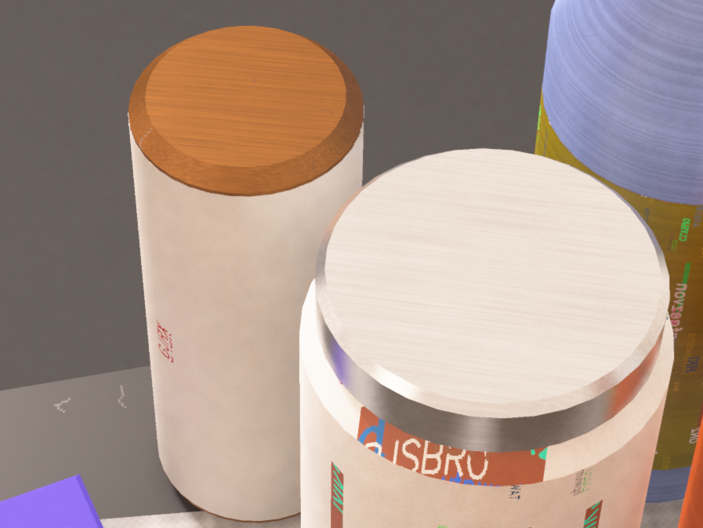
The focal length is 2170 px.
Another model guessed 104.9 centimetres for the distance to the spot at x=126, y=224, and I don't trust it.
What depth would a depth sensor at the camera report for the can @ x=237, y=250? 48.6 centimetres
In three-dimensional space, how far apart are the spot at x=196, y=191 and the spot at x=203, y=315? 4.3 centimetres
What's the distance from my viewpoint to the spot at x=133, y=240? 145.3 centimetres
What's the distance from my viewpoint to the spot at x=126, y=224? 146.2 centimetres
